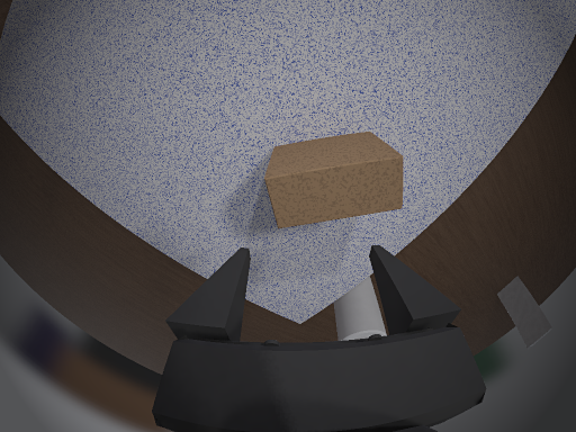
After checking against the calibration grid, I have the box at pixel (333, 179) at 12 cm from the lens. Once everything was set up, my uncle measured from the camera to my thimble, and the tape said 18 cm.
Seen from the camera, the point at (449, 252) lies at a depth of 113.9 cm.
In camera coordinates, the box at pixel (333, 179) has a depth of 12 cm.
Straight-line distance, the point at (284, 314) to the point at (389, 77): 28.3 cm.
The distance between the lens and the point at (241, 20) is 12.5 cm.
